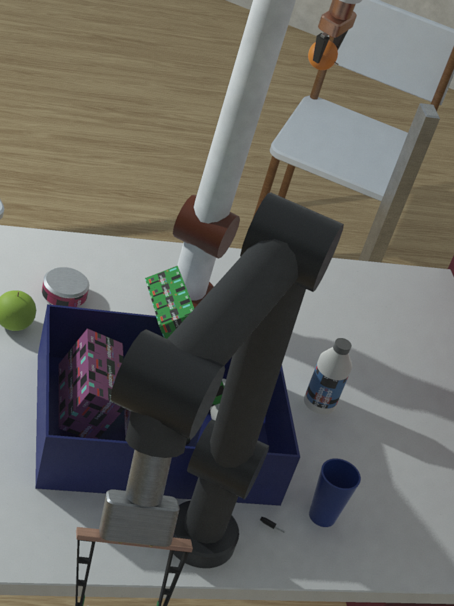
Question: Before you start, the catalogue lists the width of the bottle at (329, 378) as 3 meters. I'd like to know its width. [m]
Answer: That 3 meters doesn't fit this picture. I'd estimate 0.06 meters.

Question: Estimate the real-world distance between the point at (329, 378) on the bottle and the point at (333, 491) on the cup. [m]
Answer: roughly 0.27 meters

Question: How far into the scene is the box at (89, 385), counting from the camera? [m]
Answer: roughly 1.89 meters

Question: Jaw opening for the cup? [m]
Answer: roughly 0.06 meters

